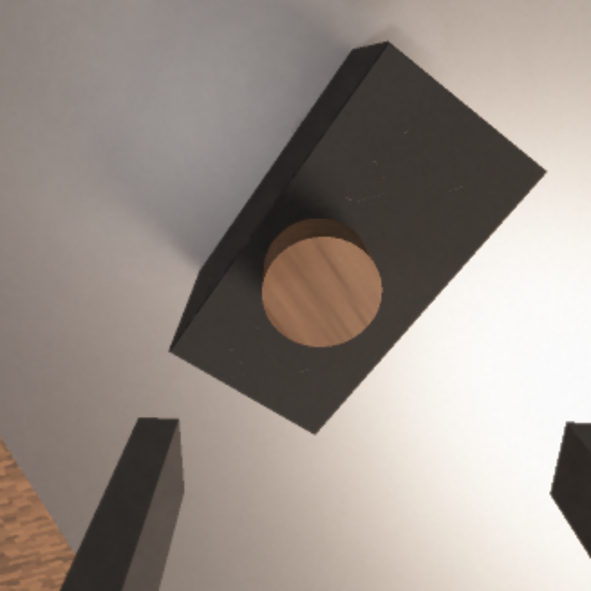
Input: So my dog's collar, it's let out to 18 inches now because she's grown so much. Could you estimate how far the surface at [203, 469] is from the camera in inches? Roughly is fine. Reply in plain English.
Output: Depth: 15 inches.
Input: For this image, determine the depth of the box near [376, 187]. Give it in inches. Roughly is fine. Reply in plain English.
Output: Estimated at 8 inches.
